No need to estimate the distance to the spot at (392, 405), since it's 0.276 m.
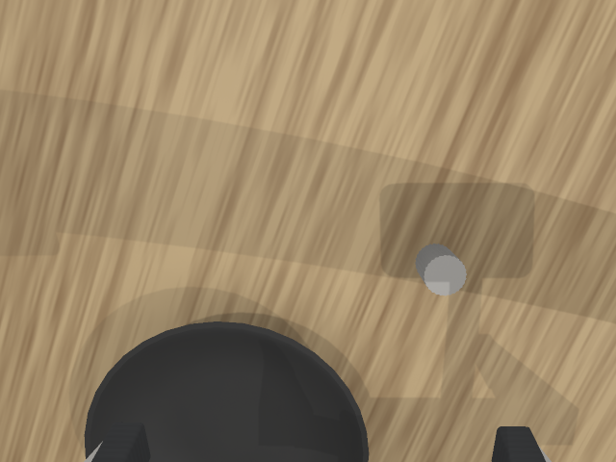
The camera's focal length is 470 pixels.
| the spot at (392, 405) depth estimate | 0.276 m |
